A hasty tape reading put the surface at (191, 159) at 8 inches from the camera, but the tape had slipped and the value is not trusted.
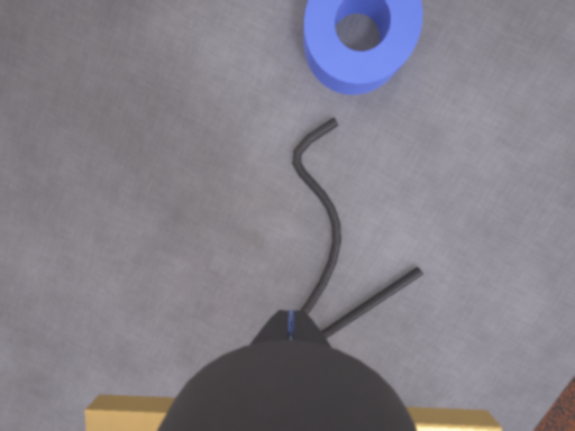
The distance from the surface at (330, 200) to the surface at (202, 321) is 5 inches.
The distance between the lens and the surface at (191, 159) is 7 inches.
